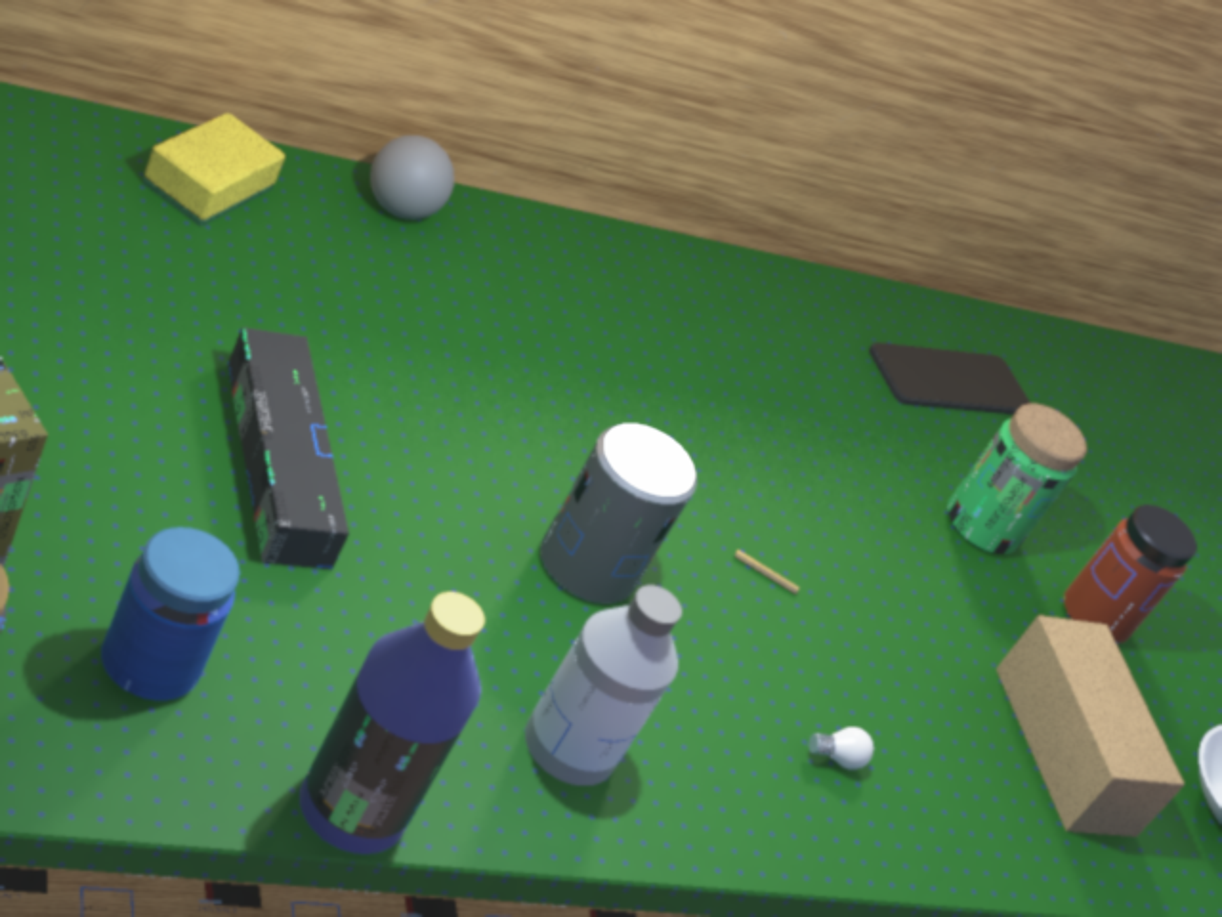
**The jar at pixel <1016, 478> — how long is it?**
approx. 4.9 inches

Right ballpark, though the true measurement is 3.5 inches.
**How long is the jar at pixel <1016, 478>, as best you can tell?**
3.5 inches

